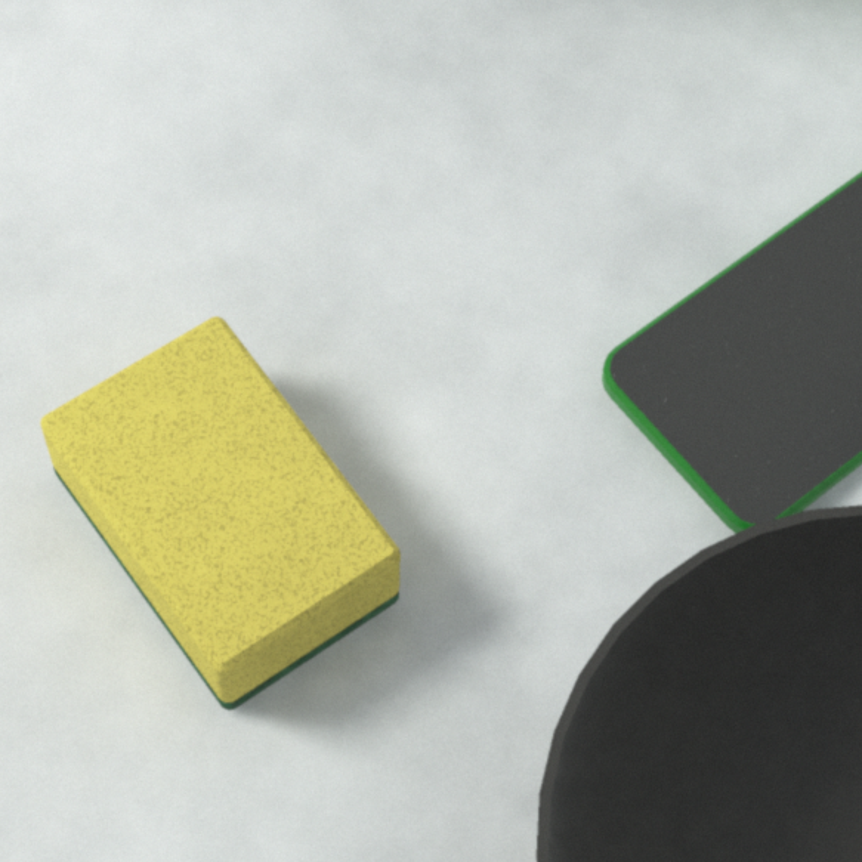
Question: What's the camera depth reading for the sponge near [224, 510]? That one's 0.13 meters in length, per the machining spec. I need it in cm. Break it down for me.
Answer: Actual size ≈ 13.0 cm (your figure)
Endpoints: (125, 368), (325, 648)
Apparent size = sqrt((325 - 125)^2 + (648 - 368)^2) = 344 px
Focal length ≈ 2250 px
Depth = focal length * actual size / apparent size = 2250 * 13.0 / 344 = 85.0 cm
